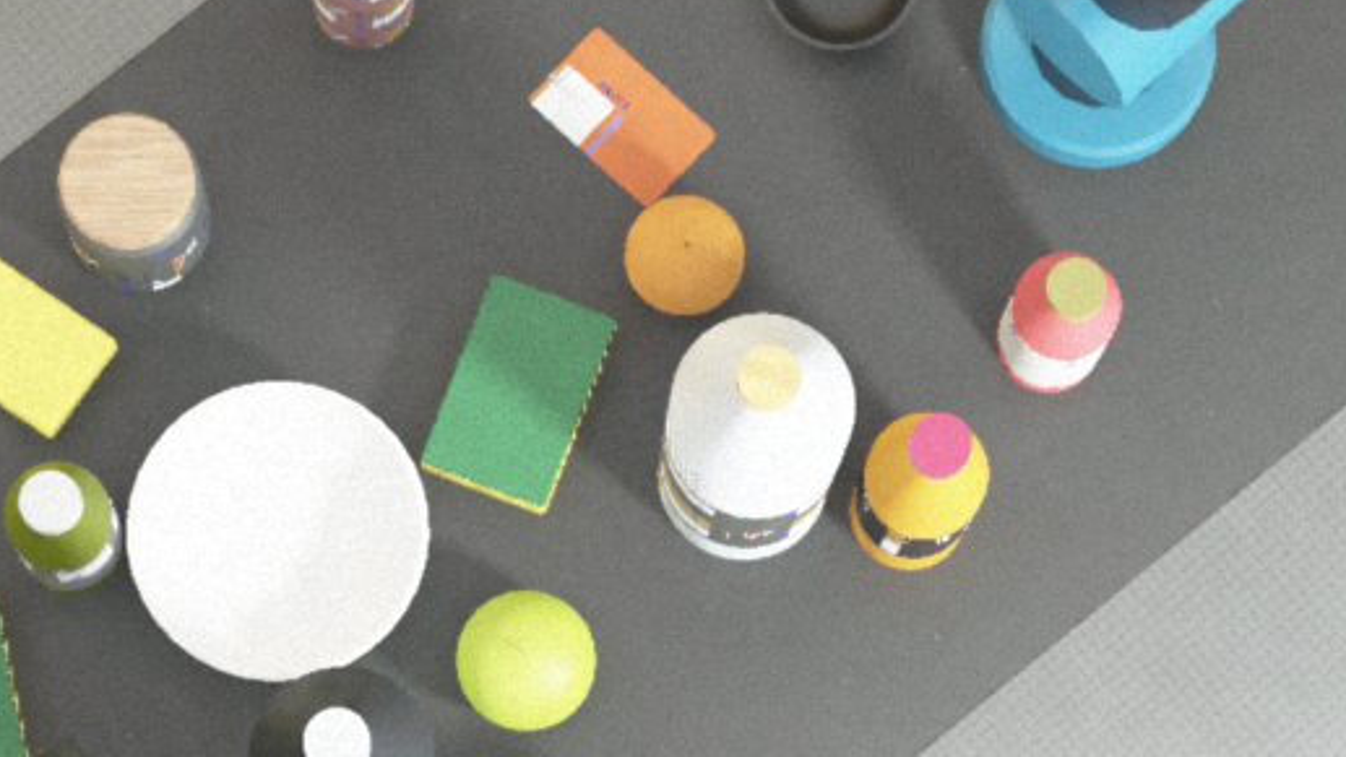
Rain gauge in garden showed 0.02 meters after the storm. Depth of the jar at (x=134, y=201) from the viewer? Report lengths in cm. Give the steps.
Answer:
Actual span ≈ 7.2 cm
Edges: (67, 224), (203, 179)
Span in the image = √((203 − 67)² + (224 − 179)²) = 143 px
Focal length ≈ 5770 px
Depth = focal length × actual span / span in the image = 5770 × 7.2 / 143 = 290.5 cm
